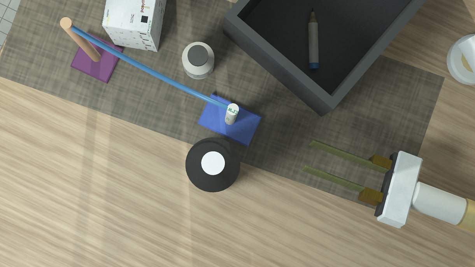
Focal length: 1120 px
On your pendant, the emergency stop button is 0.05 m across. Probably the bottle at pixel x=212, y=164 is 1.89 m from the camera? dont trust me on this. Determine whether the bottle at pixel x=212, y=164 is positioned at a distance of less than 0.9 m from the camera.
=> No
